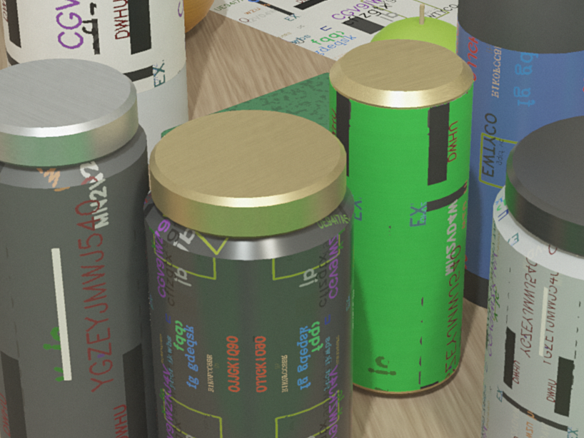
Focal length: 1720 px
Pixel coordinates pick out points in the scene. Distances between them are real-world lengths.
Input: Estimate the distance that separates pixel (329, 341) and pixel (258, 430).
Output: about 1.5 inches
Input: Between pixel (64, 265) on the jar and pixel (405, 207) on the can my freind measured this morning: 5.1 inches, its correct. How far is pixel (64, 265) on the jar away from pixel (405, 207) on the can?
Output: 5.1 inches
